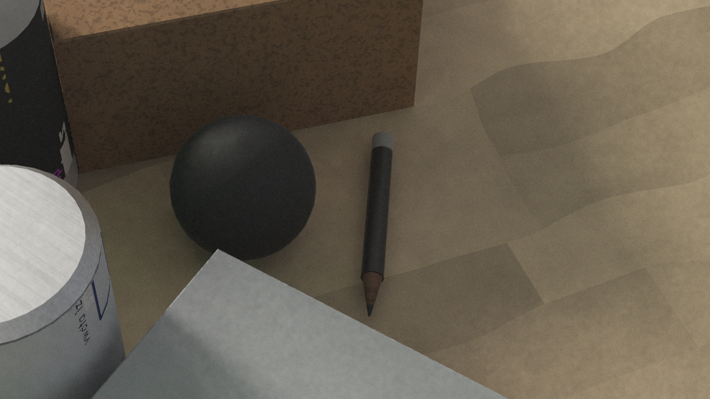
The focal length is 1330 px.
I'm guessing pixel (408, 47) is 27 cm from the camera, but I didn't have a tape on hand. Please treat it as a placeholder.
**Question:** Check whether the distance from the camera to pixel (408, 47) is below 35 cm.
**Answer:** No

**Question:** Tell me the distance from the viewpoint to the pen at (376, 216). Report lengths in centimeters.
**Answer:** Around 54 cm

